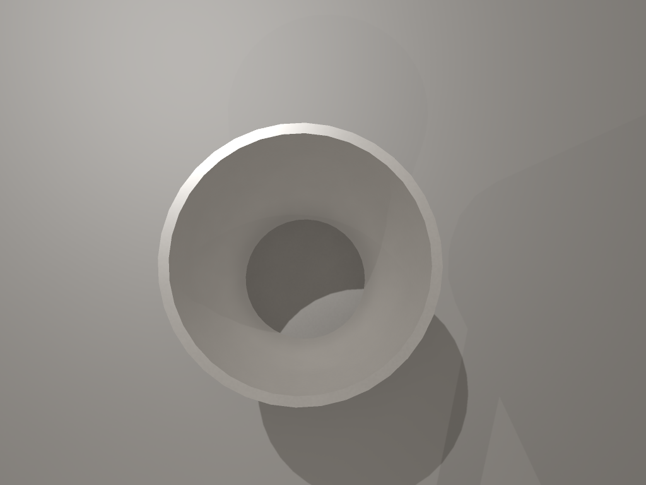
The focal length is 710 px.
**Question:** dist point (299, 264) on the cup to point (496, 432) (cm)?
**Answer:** Somewhere around 10.7 centimeters.

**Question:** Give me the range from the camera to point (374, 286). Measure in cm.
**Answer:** Estimated at 27.2 centimeters.

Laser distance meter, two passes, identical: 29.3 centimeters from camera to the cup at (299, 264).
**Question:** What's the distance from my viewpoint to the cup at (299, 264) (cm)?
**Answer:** The camera is 29.3 centimeters from the cup at (299, 264).

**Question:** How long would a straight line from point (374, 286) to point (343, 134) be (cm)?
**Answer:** Straight line: 8.7 centimeters.

